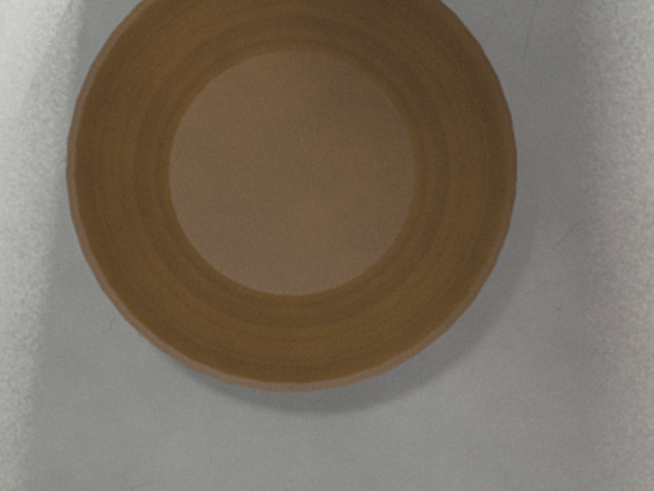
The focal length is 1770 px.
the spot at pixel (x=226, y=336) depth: 62 centimeters
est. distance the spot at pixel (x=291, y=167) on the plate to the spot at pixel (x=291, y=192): 1 centimeter
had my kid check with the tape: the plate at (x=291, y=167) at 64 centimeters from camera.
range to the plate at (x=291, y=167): 64 centimeters
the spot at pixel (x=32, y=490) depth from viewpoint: 63 centimeters
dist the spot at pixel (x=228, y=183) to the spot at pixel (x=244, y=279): 4 centimeters
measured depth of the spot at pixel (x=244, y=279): 64 centimeters
